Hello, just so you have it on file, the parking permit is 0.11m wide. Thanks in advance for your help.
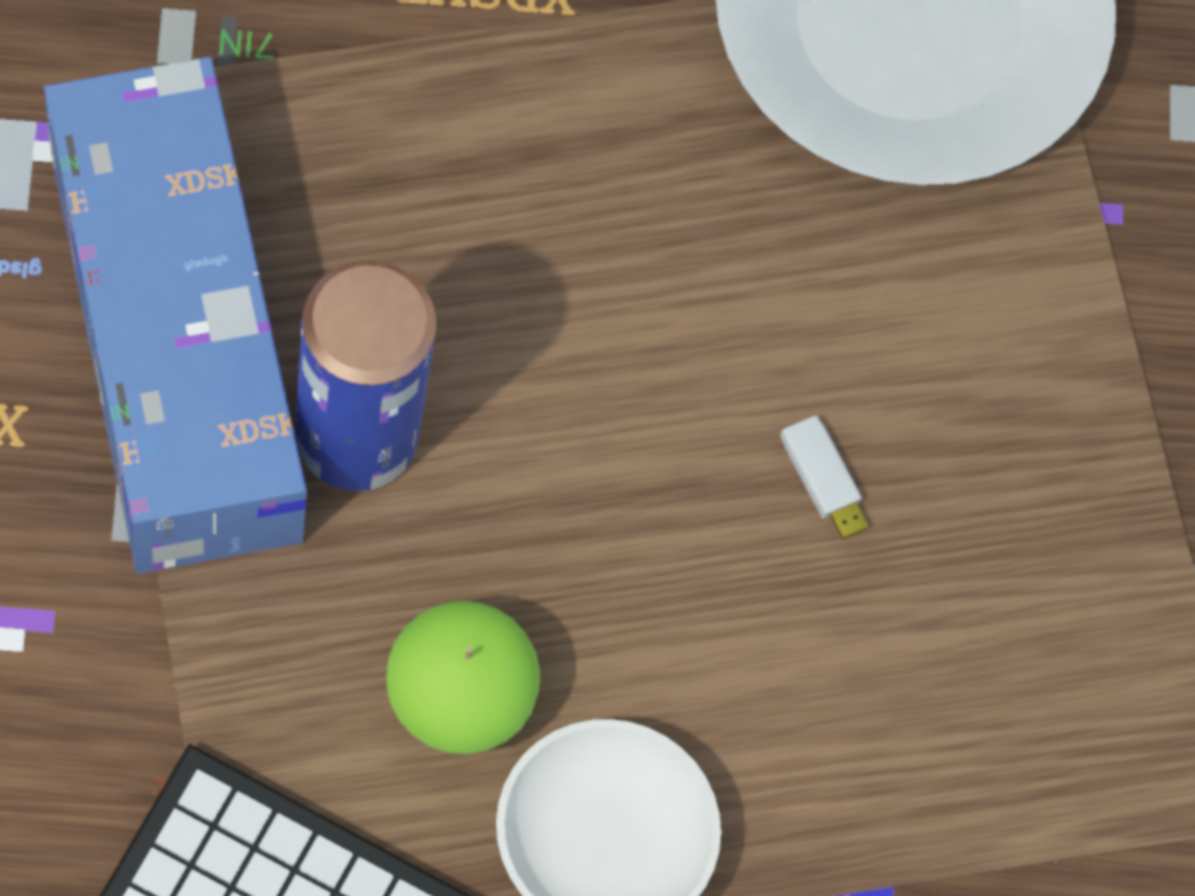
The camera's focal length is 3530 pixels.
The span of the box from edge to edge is 0.07m.
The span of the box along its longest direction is 0.21m.
